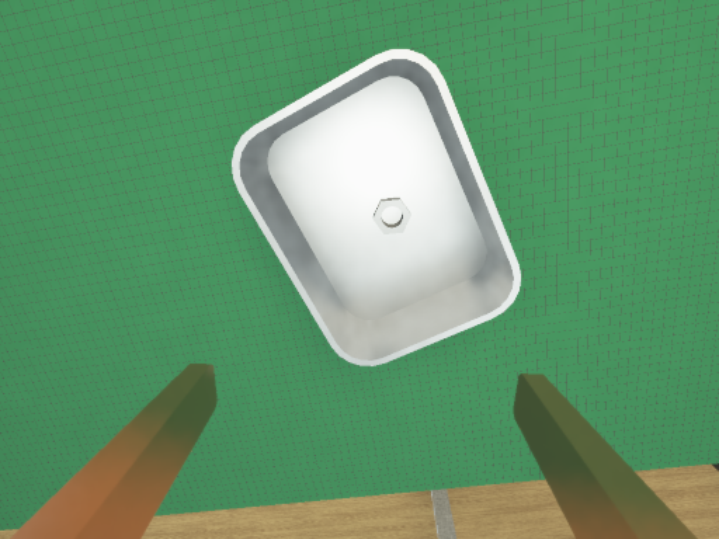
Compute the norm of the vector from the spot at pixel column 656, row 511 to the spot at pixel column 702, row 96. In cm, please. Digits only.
42.7

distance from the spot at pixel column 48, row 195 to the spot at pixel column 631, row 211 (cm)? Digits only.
58.4

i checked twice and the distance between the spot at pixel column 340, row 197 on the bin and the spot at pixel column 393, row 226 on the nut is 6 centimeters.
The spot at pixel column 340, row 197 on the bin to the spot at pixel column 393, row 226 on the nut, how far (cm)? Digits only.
6

